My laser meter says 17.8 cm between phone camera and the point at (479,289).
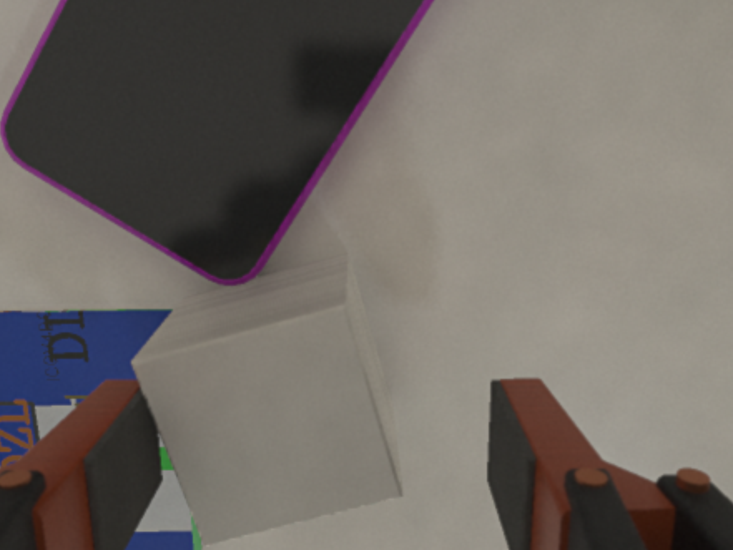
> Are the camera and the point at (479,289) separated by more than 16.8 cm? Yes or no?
Yes
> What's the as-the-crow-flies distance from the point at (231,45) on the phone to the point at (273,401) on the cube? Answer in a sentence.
The vector from the point at (231,45) on the phone to the point at (273,401) on the cube has a length of 8 cm.
